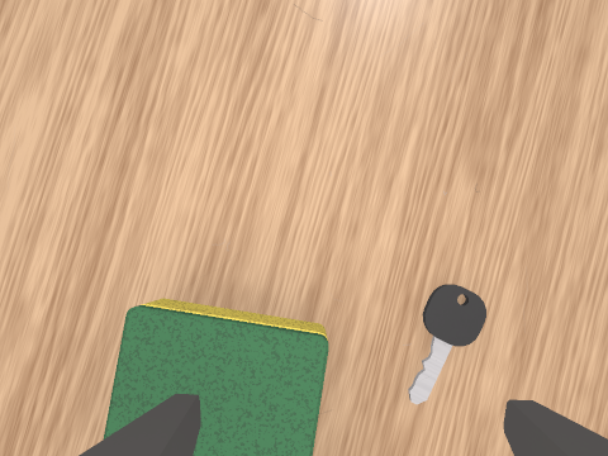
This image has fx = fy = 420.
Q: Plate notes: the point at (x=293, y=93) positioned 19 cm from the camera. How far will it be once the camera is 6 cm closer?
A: It works out to 13 cm.
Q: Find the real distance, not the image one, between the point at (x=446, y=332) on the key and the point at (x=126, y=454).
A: I get 13.2 cm.
